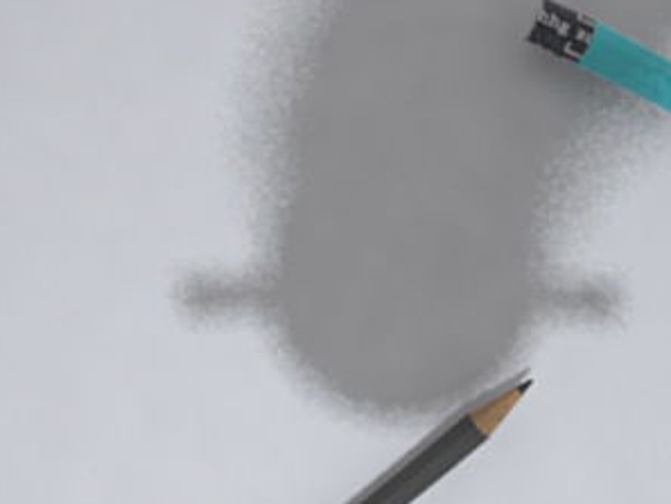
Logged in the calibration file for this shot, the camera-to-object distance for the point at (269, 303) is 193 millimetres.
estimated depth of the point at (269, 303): 193 millimetres.
